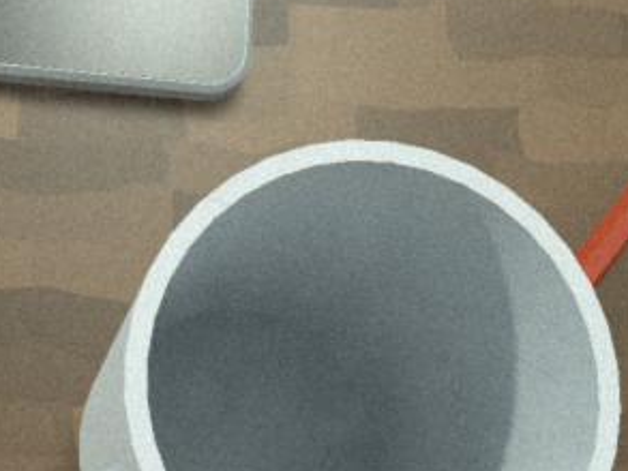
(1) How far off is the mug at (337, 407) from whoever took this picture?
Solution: Roughly 10.9 in
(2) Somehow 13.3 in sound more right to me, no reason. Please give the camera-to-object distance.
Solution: Roughly 10.9 in
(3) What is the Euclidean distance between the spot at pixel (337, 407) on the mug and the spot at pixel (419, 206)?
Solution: Roughly 3.8 in
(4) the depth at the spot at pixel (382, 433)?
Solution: Roughly 10.6 in
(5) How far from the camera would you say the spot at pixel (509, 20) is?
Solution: Roughly 12.5 in
